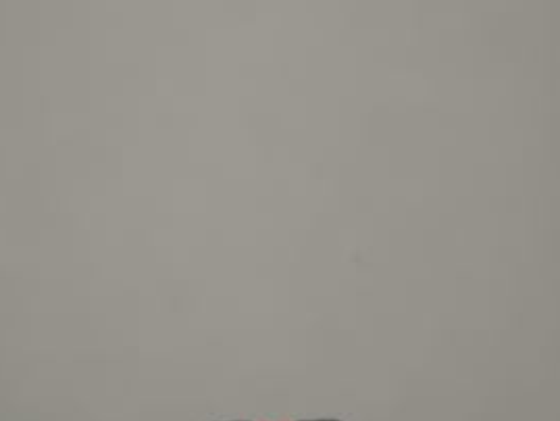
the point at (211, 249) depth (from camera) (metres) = 0.14
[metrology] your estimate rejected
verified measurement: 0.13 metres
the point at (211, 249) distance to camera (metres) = 0.13
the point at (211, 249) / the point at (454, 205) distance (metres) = 0.06
